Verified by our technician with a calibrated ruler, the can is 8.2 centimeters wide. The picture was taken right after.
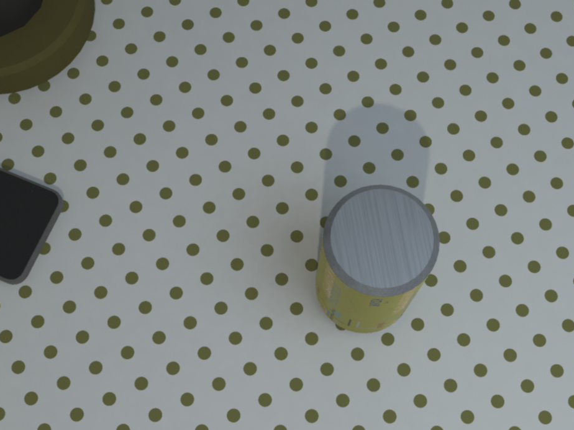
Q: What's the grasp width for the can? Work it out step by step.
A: True size ≈ 8.2 cm (from the question)
So the width is 8.2 cm.
